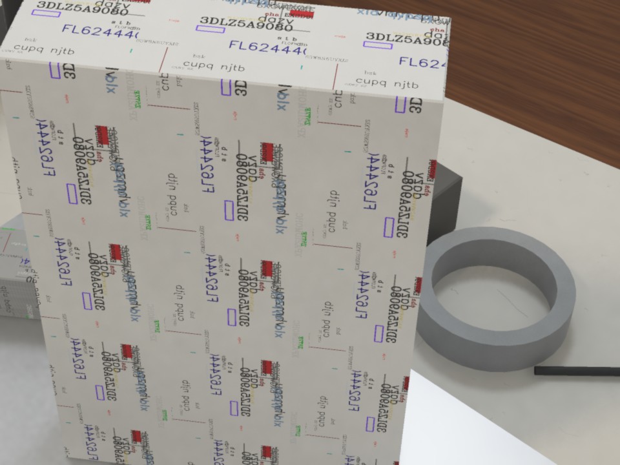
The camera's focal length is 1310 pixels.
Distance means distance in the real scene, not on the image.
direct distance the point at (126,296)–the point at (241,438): 115mm
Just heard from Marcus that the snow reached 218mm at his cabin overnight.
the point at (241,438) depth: 687mm
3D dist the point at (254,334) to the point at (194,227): 74mm
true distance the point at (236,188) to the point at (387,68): 86mm
